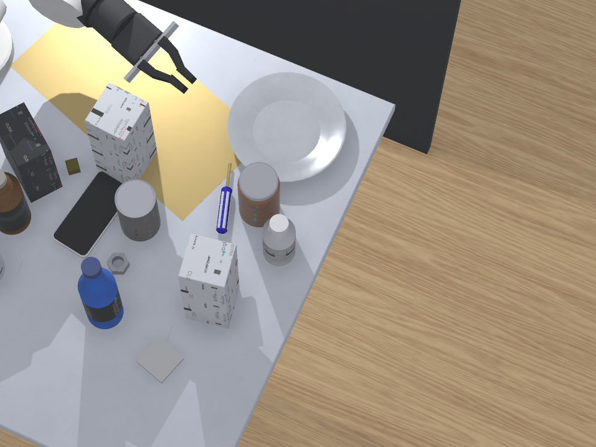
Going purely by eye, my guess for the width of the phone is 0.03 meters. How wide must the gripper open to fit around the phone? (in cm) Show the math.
Depth ~ 288.1 cm
Endpoints: (75, 202), (108, 226)
Apparent span = sqrt((108 - 75)**2 + (226 - 202)**2) = 41 px
Focal length ~ 1740 px
Physical span = depth * apparent span / focal length = 288.1 * 41 / 1740 = 6.8 cm
